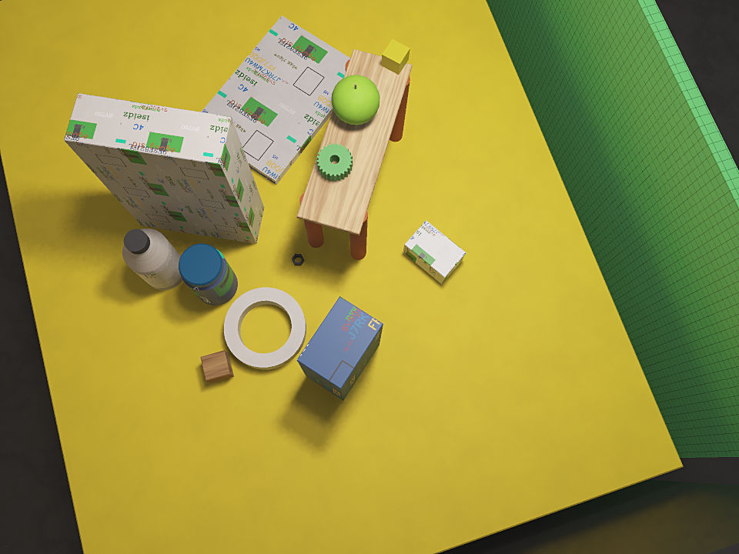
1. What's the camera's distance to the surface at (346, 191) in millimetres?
890 mm
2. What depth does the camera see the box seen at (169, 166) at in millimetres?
795 mm
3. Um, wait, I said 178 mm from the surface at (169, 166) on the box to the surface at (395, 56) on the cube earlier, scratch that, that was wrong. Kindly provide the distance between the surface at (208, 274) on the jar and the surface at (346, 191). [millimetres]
210 mm
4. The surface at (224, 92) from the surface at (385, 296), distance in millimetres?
406 mm
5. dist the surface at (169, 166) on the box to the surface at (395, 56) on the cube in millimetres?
327 mm
